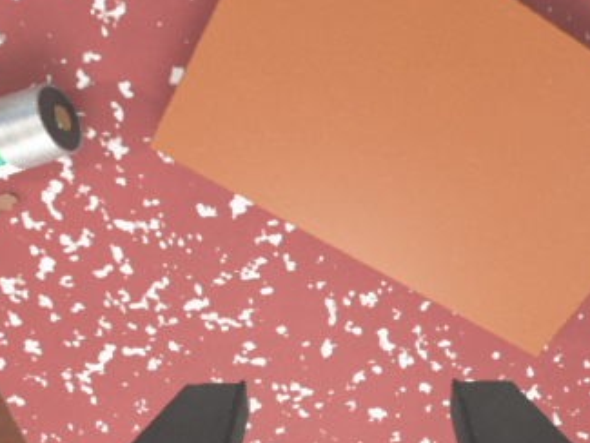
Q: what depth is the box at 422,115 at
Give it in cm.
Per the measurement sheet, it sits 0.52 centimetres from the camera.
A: 0.52 centimetres can't be right. It looks like about 26.4 centimetres.
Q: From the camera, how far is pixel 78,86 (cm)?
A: 29.8 centimetres.
